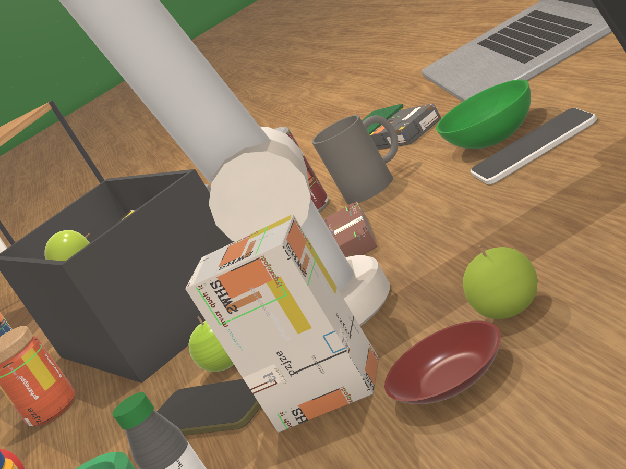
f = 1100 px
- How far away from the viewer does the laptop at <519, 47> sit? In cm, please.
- 168.3 centimetres
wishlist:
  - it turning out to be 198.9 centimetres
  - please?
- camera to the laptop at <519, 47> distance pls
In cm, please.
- 168.3 centimetres
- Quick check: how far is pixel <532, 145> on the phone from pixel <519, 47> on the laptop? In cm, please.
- 43.9 centimetres
